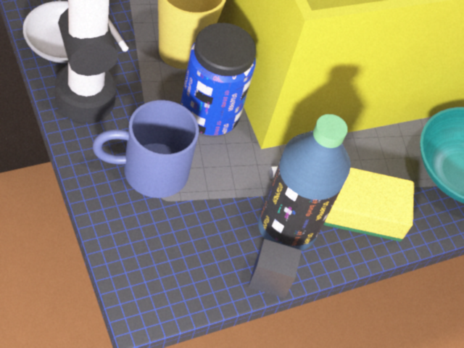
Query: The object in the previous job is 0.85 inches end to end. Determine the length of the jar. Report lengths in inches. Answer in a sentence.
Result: It's about 5.3 inches long.
